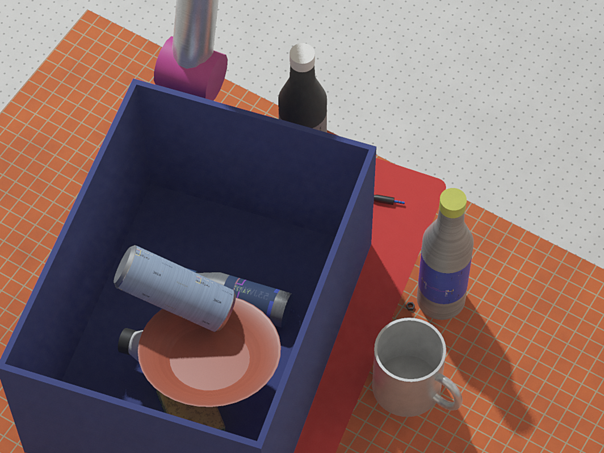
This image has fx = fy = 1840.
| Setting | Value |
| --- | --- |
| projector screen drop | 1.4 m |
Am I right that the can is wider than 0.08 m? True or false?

false

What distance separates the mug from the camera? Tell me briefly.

About 2.21 m from the camera.

